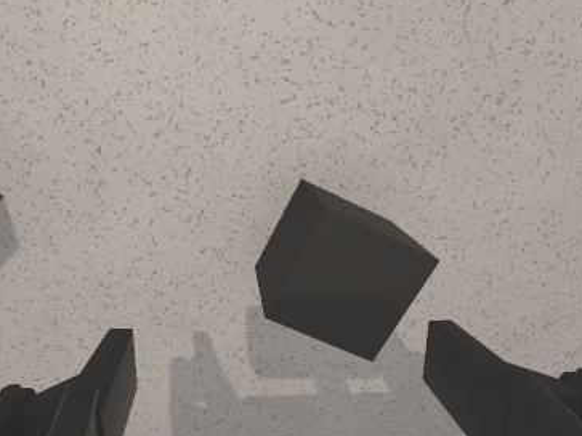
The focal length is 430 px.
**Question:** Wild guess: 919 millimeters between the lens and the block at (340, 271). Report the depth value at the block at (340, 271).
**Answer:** Approximately 181 millimeters

